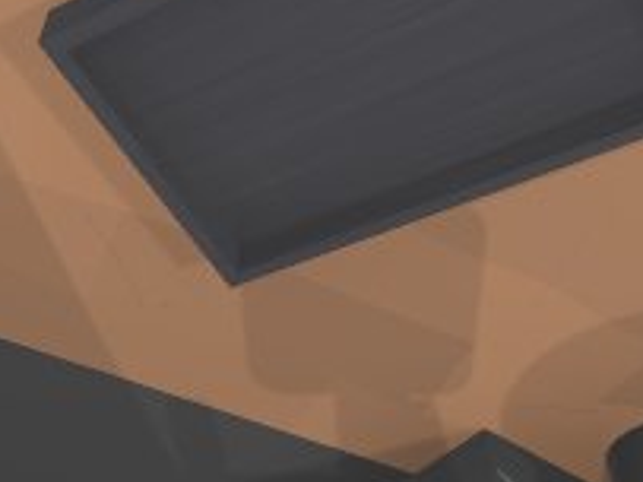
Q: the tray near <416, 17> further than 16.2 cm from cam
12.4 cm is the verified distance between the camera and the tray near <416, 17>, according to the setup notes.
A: no
